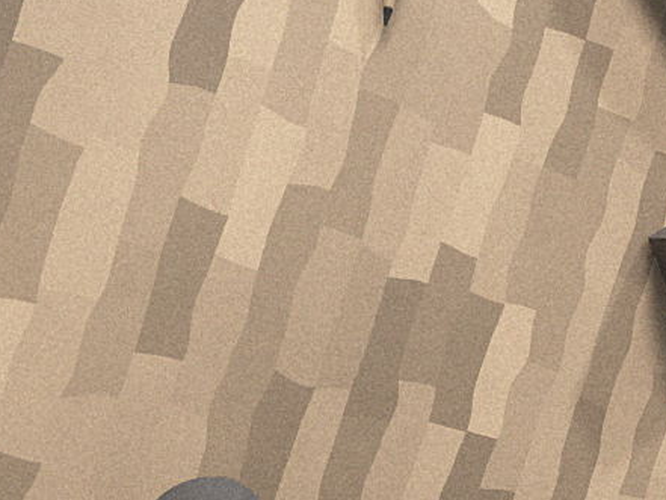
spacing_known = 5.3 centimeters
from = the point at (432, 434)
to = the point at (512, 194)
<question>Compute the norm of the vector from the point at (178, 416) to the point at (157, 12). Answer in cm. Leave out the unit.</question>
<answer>7.3</answer>
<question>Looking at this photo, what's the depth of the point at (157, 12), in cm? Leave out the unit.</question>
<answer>10.9</answer>
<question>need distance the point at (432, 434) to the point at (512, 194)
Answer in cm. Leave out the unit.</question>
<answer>5.3</answer>
